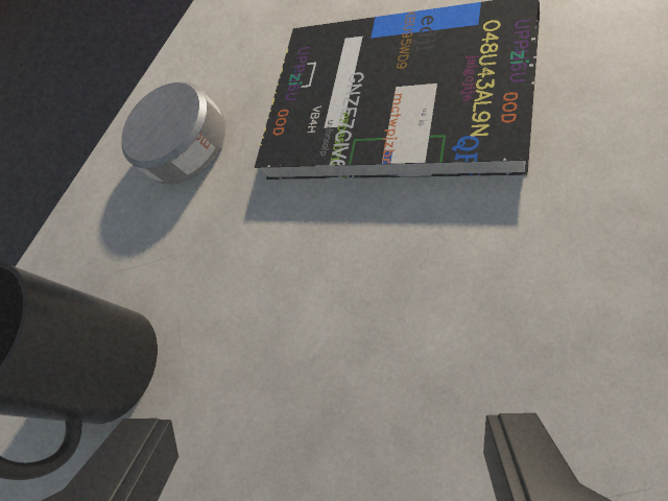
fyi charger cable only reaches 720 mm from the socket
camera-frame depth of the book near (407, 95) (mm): 364
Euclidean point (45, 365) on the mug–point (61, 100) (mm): 1704
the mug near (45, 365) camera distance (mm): 310
